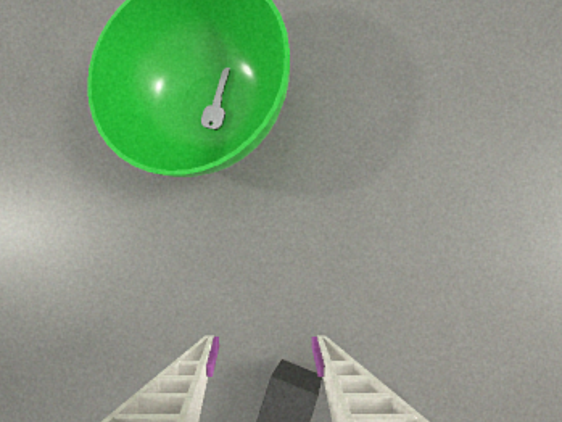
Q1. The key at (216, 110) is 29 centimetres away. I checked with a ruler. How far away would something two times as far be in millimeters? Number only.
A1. 580

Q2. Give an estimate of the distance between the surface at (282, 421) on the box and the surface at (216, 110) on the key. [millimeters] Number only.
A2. 232

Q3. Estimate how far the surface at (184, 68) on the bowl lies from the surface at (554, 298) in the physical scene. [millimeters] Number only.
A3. 322

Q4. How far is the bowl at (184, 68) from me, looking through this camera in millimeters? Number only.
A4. 301

